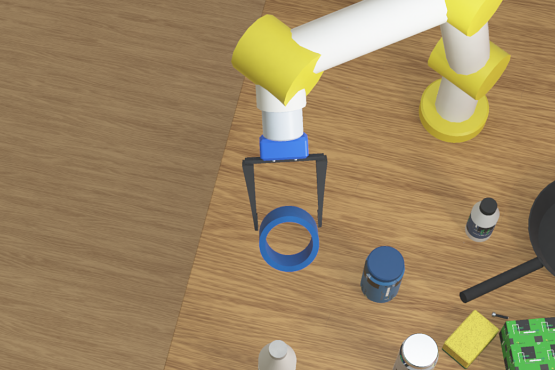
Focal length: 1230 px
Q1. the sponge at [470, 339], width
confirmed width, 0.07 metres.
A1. 0.07 metres.

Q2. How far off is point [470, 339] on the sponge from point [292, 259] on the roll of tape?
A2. 0.47 metres.

